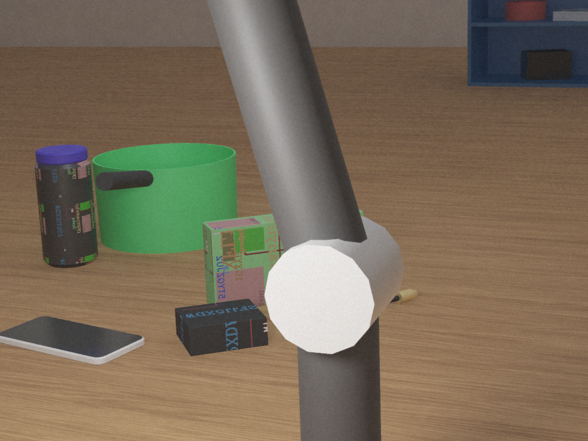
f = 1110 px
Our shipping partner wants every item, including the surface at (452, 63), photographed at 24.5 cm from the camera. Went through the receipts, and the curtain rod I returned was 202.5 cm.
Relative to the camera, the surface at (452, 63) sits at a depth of 362.9 cm.
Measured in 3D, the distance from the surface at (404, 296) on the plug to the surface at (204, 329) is 25.4 cm.
